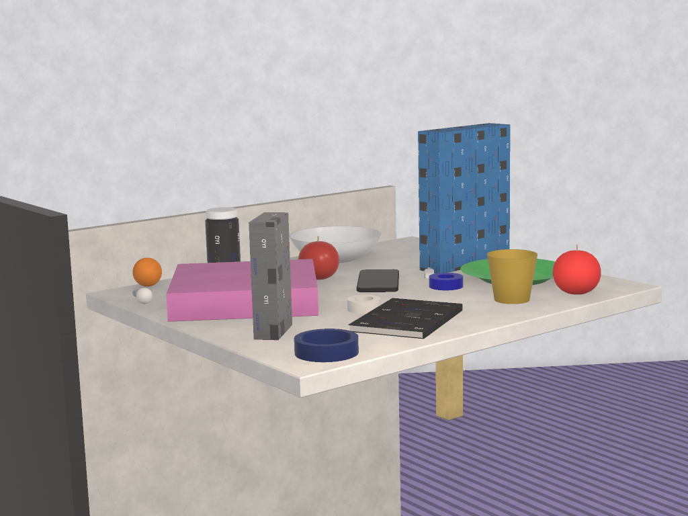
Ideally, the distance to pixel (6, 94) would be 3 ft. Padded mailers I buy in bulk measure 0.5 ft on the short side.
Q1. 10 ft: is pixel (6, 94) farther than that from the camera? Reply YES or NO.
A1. YES

